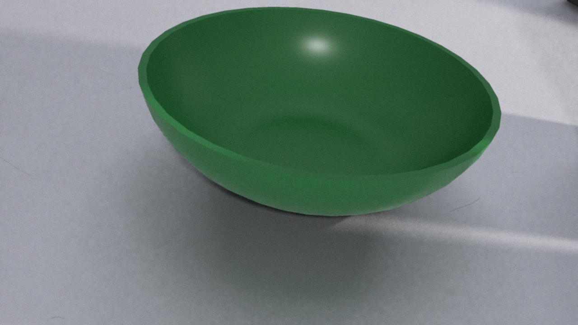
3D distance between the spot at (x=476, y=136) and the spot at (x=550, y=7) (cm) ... 26.4
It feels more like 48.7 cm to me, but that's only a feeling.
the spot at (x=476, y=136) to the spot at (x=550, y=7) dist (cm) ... 26.4
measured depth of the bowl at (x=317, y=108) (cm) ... 31.5
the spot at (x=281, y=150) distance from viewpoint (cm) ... 28.4
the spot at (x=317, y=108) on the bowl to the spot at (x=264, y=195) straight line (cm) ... 10.1
